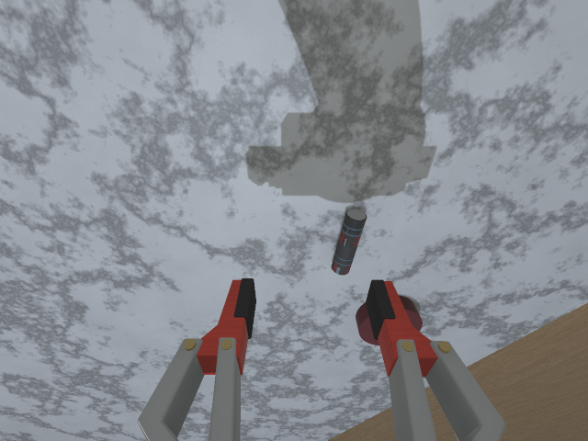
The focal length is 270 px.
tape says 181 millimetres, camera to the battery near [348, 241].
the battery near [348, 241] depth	181 millimetres
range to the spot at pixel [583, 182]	173 millimetres
